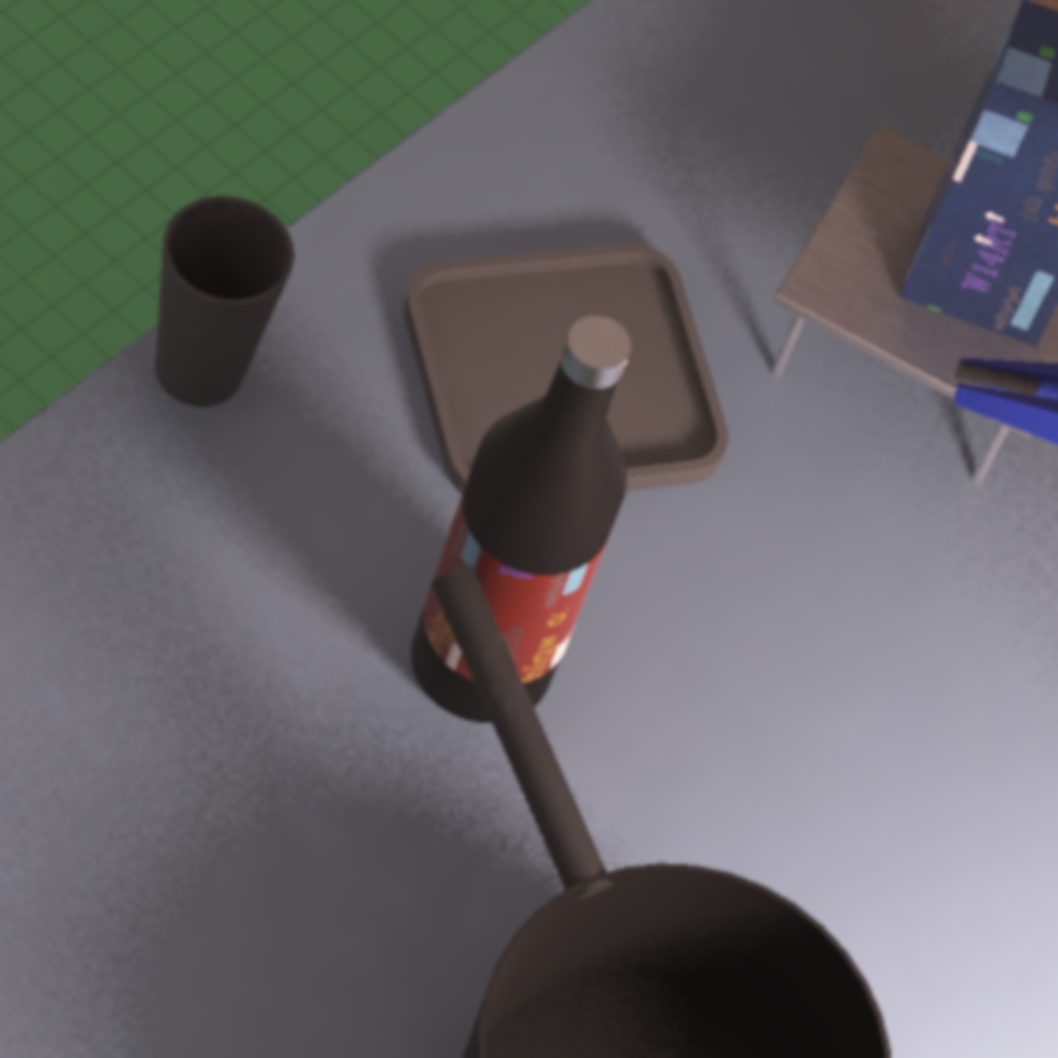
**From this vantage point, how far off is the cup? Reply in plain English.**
I'd say 240 cm.

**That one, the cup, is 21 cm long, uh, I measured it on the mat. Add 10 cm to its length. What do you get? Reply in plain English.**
It works out to 31 cm.

